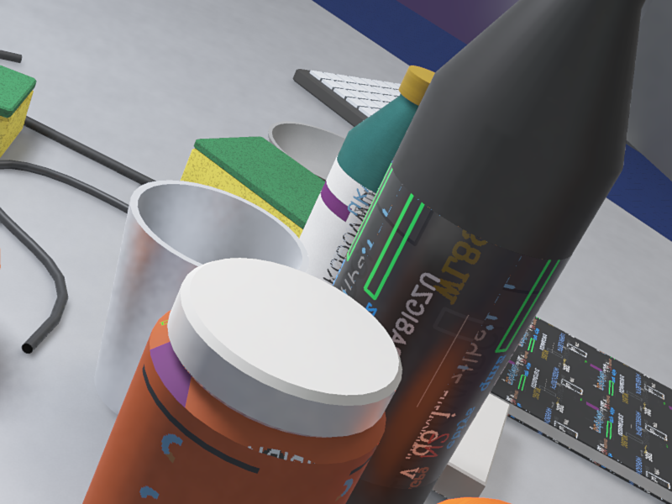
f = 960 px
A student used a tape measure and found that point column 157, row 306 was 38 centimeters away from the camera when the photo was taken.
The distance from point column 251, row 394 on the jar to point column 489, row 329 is 12.5 centimeters.
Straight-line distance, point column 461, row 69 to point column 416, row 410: 12.6 centimeters.
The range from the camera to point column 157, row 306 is 38 centimeters.
